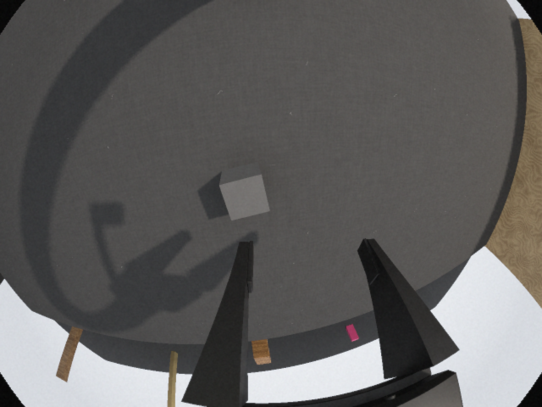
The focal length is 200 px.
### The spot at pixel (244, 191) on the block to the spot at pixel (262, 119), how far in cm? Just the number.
6.6

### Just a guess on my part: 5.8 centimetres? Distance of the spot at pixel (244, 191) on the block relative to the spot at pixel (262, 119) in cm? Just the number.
6.6

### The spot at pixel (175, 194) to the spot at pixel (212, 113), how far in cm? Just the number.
8.8

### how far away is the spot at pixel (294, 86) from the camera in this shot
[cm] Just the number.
15.4

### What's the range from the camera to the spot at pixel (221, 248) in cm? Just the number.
22.5

